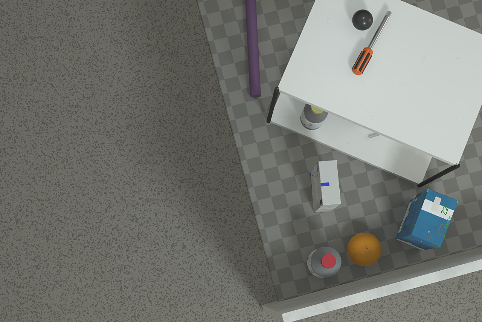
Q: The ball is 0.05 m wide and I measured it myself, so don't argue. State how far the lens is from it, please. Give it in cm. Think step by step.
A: Physical span: about 5.0 cm (given)
Edges: (352, 19), (372, 19)
Span in the image = 372 - 352 = 20 px
Focal length: about 850 px
Depth = focal length * physical span / span in the image = 850 * 5.0 / 20 = 212.5 cm
